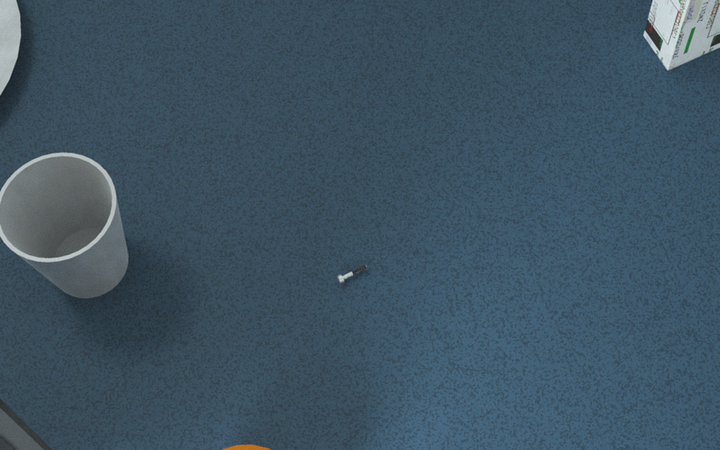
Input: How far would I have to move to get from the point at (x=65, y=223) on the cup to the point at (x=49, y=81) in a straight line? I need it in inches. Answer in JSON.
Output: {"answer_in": 6}
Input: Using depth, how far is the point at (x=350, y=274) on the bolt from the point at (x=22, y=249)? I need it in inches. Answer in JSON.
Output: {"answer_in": 9.8}
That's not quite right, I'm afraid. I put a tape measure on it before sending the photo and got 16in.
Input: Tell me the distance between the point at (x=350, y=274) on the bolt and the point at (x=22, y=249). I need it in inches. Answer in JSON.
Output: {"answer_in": 16}
